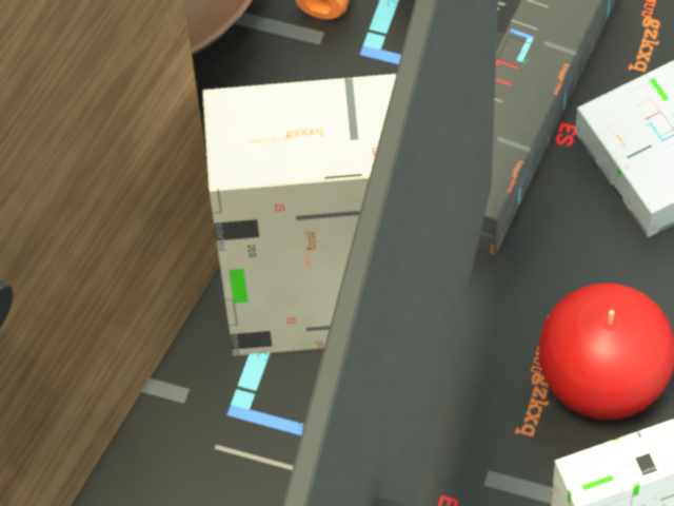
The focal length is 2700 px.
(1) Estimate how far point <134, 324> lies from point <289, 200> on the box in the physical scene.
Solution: 0.12 metres.
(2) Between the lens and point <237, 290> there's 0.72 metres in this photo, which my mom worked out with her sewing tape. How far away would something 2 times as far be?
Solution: 1.44 metres.
